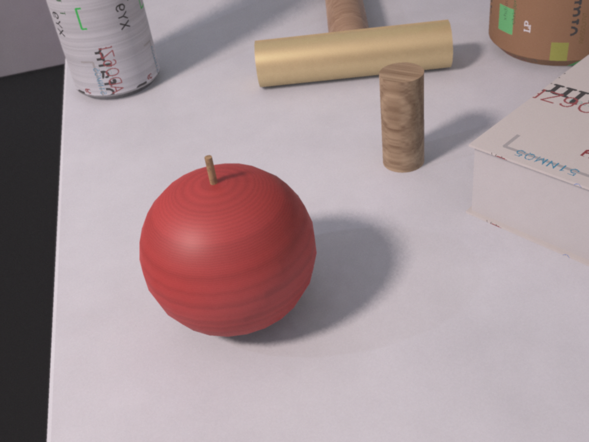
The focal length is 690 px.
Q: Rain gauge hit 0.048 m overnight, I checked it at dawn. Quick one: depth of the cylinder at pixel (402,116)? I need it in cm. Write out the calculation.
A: True size ≈ 1.9 cm
Edge pixels: (381, 117), (423, 117)
Size in pixels = 423 − 381 = 42 px
Depth = focal length × true size ÷ size in pixels = 690 × 1.9 ÷ 42 = 31.2 cm
